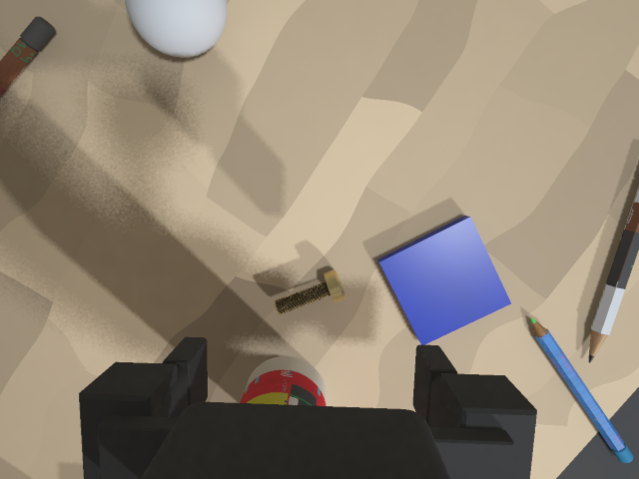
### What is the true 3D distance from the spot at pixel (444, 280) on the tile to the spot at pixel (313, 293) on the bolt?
6 cm

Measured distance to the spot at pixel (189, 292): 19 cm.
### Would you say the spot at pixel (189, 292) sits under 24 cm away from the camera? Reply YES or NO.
YES

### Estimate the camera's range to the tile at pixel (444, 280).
18 cm

